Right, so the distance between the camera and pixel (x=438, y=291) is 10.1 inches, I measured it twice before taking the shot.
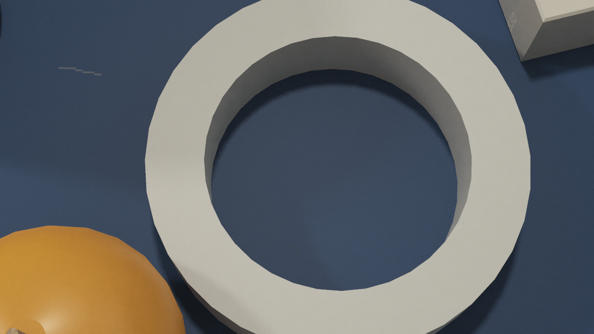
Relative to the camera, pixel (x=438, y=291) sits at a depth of 10.1 inches.
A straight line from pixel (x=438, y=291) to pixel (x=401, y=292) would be 0.4 inches long.
